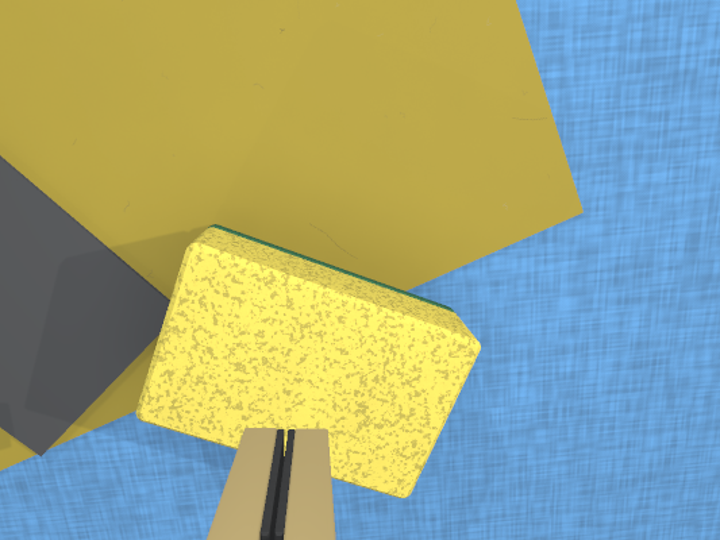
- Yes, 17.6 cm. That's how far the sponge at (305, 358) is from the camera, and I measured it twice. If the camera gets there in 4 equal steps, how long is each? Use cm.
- 4.4 centimetres
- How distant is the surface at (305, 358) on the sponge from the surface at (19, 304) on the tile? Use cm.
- 12.1 centimetres
